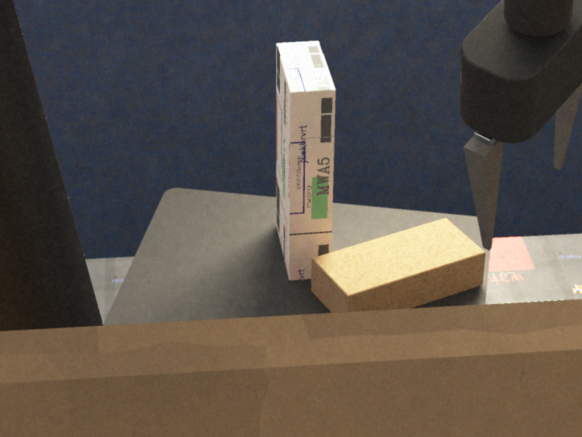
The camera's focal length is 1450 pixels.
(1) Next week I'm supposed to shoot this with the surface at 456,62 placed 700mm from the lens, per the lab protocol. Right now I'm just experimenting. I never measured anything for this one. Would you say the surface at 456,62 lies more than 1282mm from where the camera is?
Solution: Yes.
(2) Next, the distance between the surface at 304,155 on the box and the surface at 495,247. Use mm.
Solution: 214
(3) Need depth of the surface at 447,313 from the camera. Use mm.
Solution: 360
